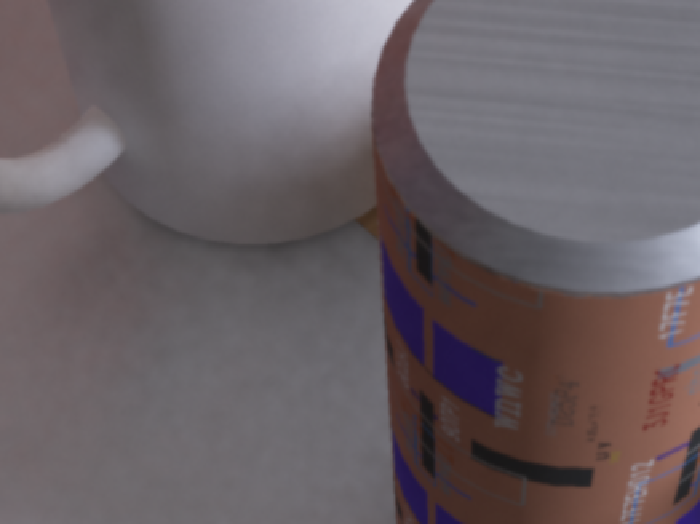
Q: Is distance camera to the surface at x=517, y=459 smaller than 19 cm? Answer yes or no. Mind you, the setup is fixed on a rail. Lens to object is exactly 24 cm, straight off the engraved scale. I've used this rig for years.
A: no
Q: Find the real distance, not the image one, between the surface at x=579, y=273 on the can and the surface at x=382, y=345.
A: approximately 14.9 cm
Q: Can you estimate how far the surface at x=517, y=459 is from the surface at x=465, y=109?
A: approximately 5.4 cm
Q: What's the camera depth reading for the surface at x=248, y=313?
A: approximately 35.3 cm
